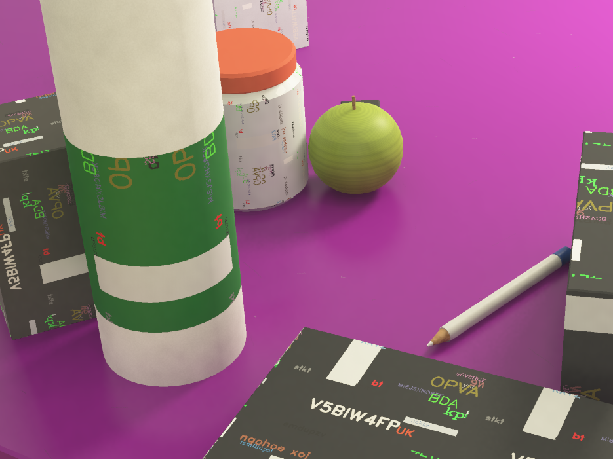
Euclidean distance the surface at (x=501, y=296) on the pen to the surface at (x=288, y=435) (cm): 20
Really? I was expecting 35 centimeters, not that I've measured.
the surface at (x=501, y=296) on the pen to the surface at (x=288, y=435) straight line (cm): 20
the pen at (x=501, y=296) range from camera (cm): 80
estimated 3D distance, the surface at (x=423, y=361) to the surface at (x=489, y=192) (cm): 25
